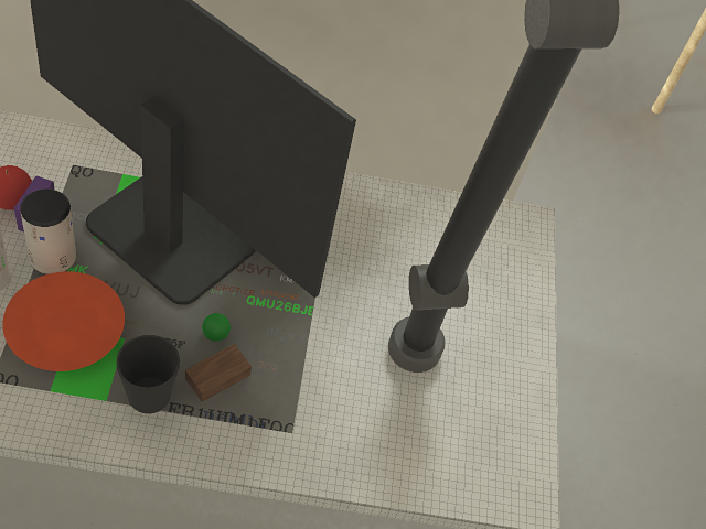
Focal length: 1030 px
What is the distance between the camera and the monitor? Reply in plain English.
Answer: The camera is separated from the monitor by 1.34 meters.
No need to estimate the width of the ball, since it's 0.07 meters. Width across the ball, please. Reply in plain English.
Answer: For the ball, the width is 0.07 meters.
